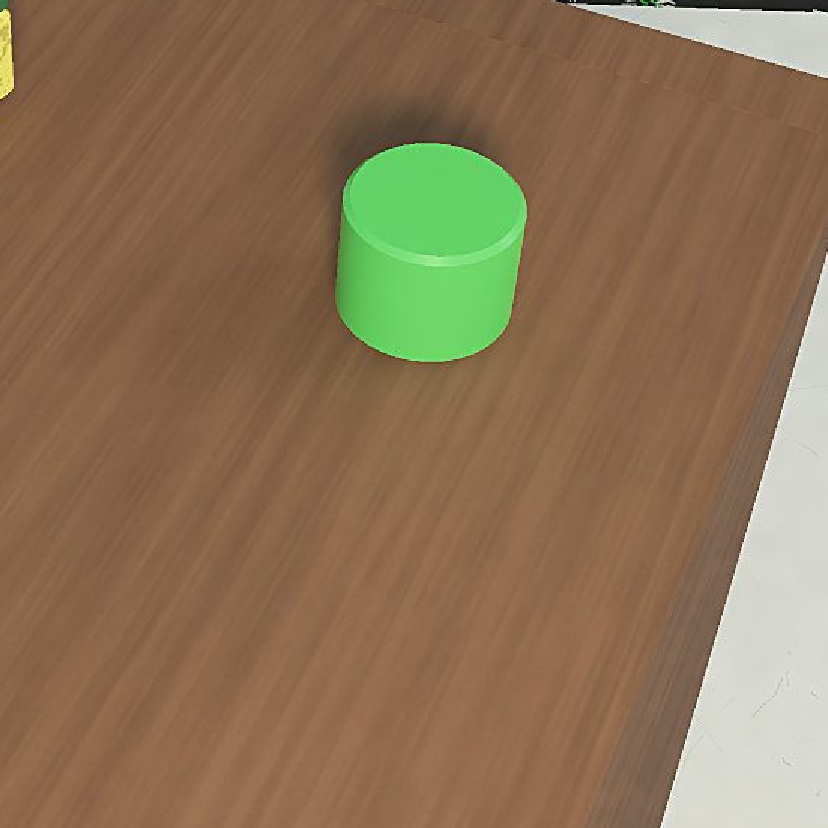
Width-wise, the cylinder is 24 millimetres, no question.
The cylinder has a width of 24 millimetres.
